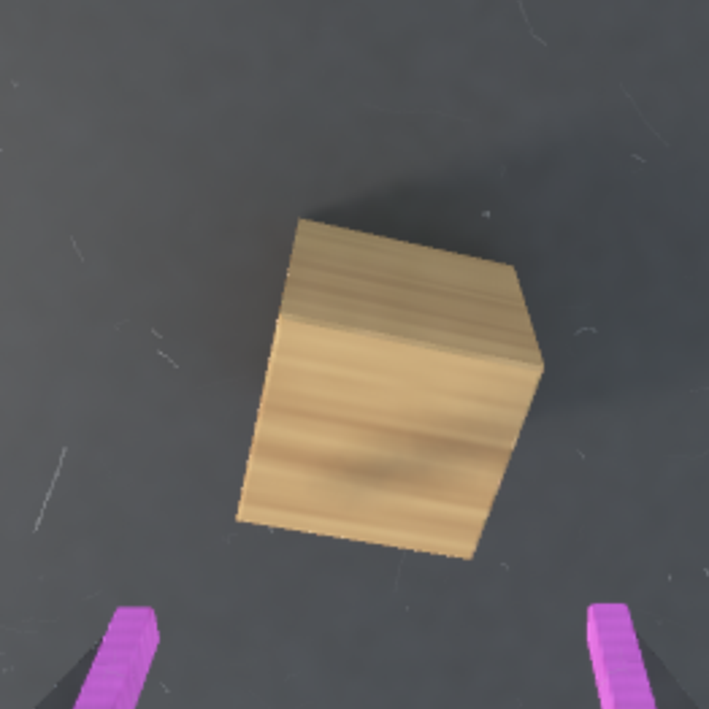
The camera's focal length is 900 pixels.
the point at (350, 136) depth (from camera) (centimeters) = 17.4
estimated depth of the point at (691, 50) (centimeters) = 16.4
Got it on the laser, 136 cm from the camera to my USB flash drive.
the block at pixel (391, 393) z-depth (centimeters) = 15.5
